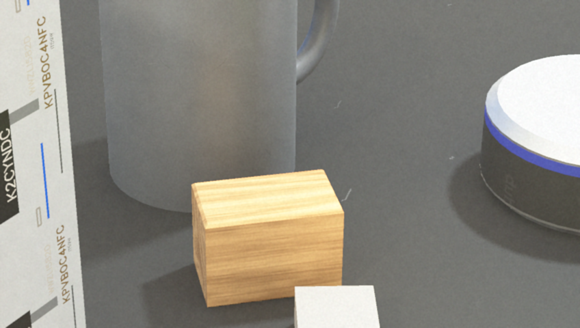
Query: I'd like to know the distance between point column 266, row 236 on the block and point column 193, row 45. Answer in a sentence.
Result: The distance from point column 266, row 236 on the block to point column 193, row 45 is 2.9 in.
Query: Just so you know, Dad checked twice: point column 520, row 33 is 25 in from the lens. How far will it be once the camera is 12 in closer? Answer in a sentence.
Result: That would be 13 in.
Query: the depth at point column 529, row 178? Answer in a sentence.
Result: The z-distance from the camera to point column 529, row 178 is 19.1 in.
